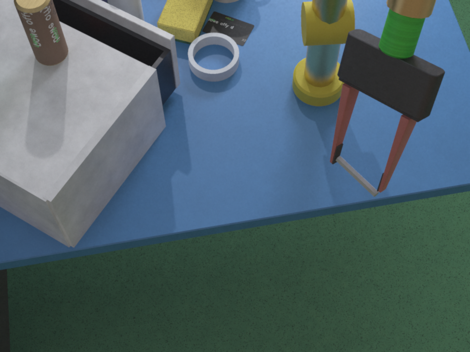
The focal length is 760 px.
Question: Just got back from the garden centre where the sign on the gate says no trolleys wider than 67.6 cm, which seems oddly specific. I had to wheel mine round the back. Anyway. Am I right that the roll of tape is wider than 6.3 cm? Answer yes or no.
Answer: Yes.

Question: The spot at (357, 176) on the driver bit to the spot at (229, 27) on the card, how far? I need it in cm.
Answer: Approximately 52.7 cm.

